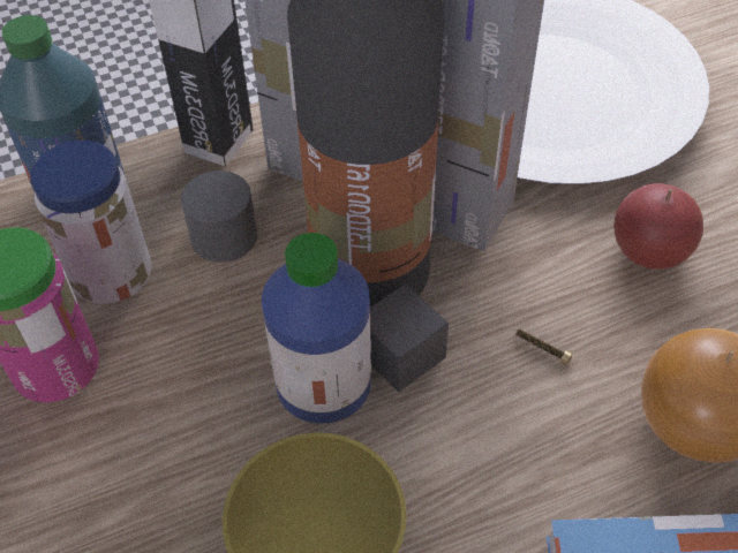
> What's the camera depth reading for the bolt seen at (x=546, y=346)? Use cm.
67.6
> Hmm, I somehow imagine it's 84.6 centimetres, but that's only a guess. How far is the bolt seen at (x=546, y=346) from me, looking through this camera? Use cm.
67.6
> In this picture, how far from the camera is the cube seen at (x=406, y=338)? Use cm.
63.8
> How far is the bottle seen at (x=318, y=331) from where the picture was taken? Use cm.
57
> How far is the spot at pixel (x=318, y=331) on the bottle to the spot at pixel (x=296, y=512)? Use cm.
12.1
